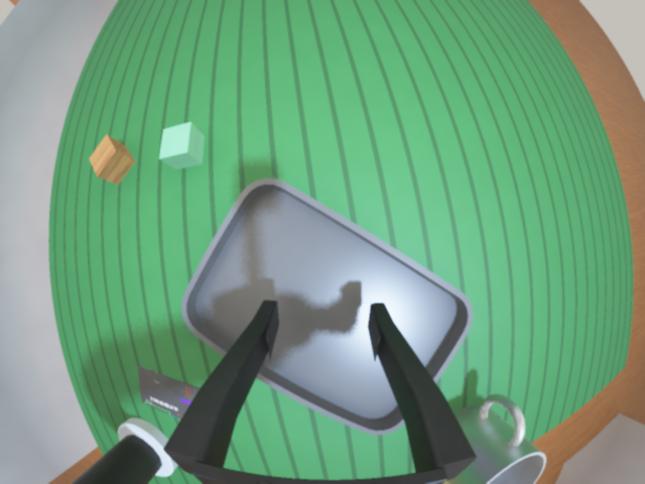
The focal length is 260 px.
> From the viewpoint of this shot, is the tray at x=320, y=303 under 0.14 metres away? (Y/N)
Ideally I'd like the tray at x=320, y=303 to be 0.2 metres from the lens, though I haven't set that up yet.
N
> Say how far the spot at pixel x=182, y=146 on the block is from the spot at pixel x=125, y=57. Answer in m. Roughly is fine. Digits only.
0.29
